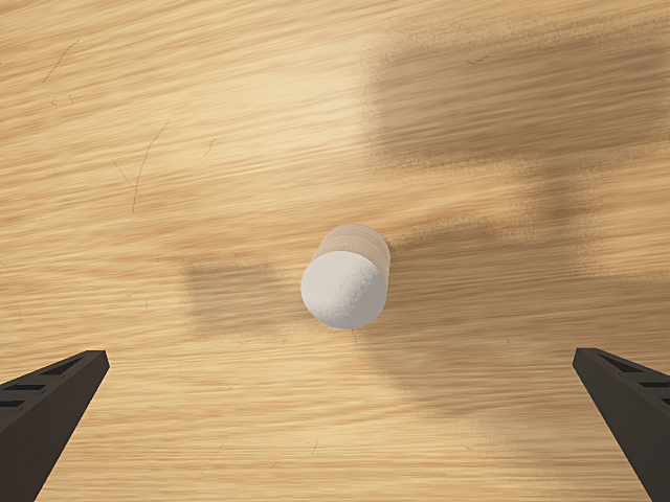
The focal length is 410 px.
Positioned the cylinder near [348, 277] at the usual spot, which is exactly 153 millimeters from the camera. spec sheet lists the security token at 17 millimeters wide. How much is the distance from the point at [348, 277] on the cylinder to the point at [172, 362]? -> In the real scene, the point at [348, 277] on the cylinder and the point at [172, 362] are separated by 132 millimeters, point to point.
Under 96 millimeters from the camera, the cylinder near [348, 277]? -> no
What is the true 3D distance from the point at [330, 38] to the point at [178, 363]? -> The point at [330, 38] and the point at [178, 363] are 182 millimeters apart.
